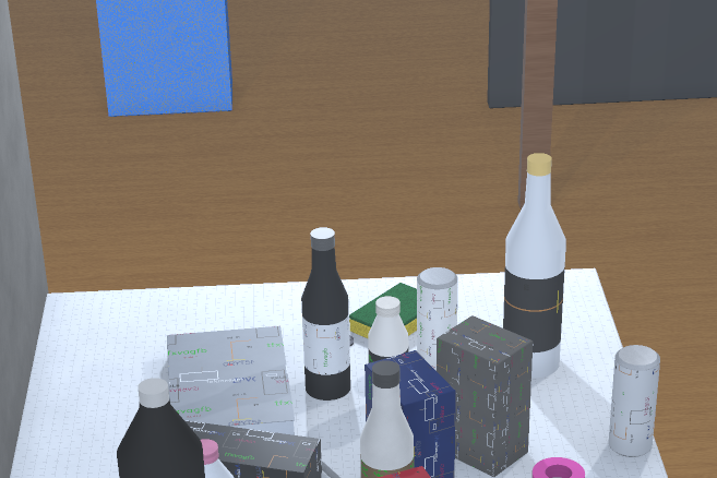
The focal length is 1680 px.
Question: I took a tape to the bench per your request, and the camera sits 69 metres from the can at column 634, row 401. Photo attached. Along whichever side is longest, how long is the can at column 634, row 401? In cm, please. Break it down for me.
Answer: 69 metres can't be right, so I'll go by the picture.
Depth ≈ 202.3 cm
Edge pixels: (630, 456), (638, 344)
Span in pixels = √((638 - 630)² + (456 - 344)²) = 112 px
Actual span = depth · span in pixels / focal length = 202.3 · 112 / 1680 = 13.5 cm
